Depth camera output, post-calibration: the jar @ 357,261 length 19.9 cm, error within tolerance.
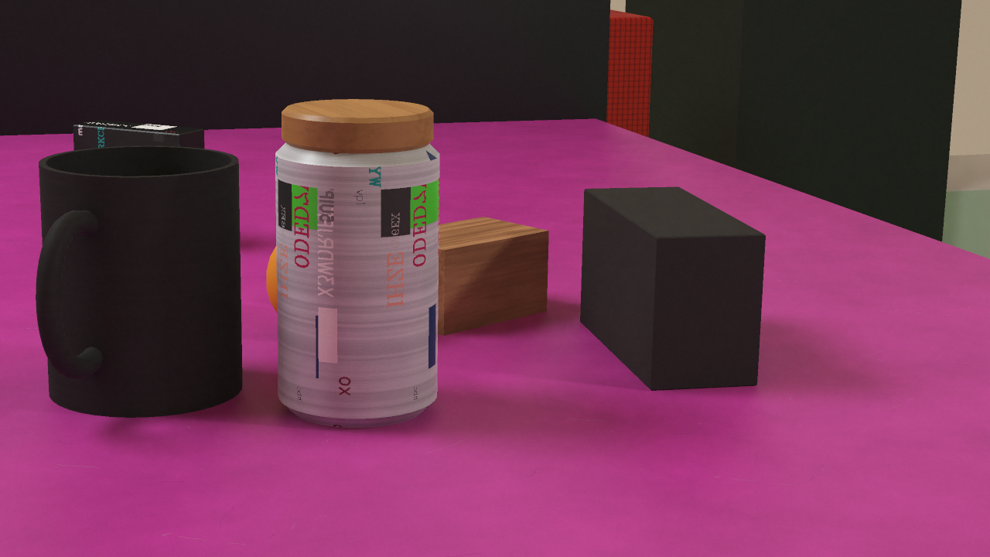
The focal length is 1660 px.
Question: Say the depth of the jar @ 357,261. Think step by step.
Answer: Actual size ≈ 19.9 cm (given)
Endpoints: (357, 99), (357, 427)
Size in pixels = 427 - 99 = 328 px
Depth = focal length × actual size / size in pixels = 1660 × 19.9 / 328 = 100.7 cm
